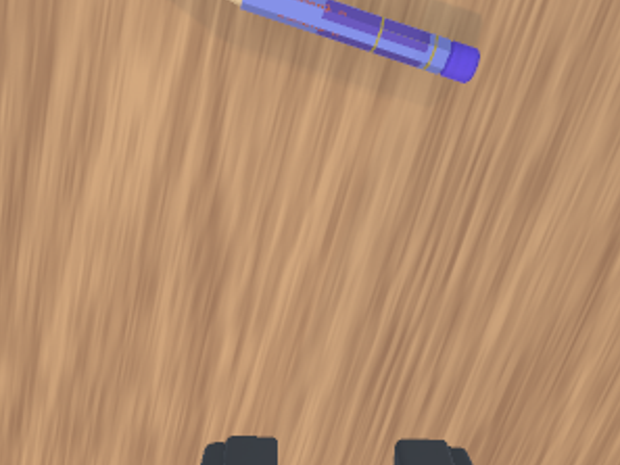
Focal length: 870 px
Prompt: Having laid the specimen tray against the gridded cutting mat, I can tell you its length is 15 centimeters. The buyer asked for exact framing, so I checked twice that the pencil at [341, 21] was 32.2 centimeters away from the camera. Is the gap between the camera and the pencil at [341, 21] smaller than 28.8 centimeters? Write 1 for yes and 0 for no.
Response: 0

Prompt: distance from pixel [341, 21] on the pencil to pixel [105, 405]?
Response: 20.2 centimeters.

